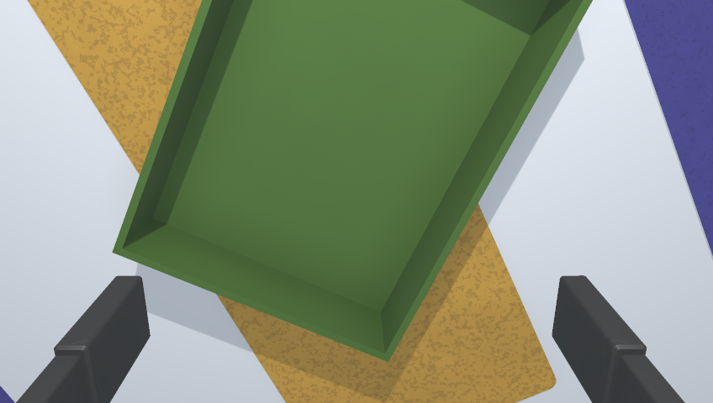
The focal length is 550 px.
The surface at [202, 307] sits 16.9 in from the camera.
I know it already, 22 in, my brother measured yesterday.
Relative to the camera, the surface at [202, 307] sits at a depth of 22 in.
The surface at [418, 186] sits 20.3 in from the camera.
